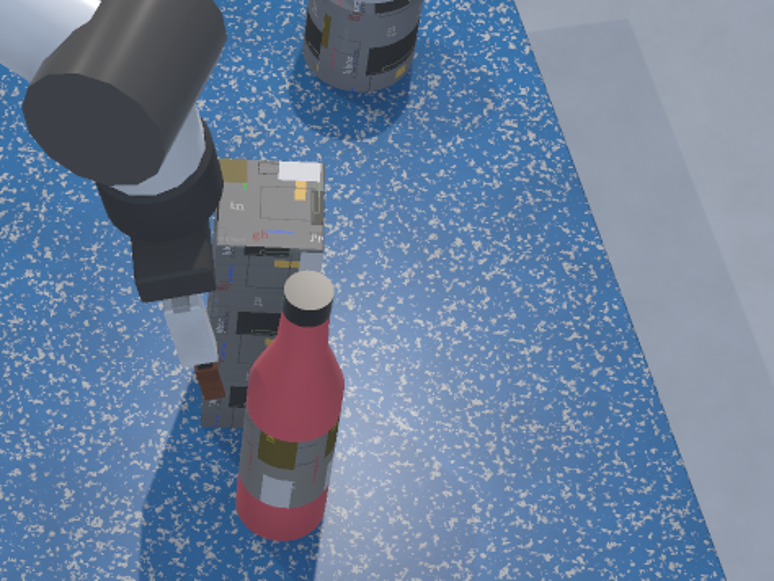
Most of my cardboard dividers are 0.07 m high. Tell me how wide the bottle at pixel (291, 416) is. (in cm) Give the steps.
Depth: about 169.9 cm
Edges: (248, 400), (340, 410)
Size in the image = sqrt((340 - 248)^2 + (410 - 400)^2) = 93 px
Focal length: about 2730 px
Actual size = depth * size in the image / focal length = 169.9 * 93 / 2730 = 5.8 cm
